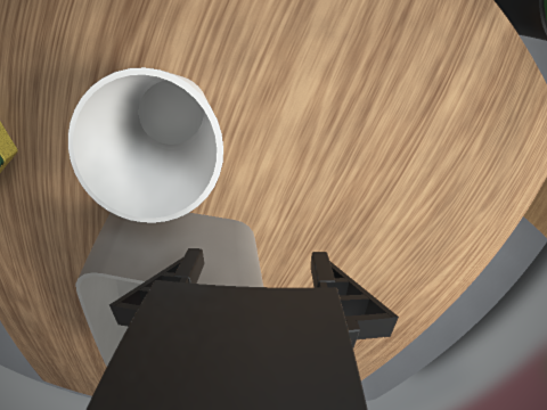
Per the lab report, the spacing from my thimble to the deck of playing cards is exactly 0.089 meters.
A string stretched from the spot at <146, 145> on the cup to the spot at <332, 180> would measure 0.162 meters.
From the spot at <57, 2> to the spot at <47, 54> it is 0.042 meters.
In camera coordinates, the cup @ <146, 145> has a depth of 0.181 meters.
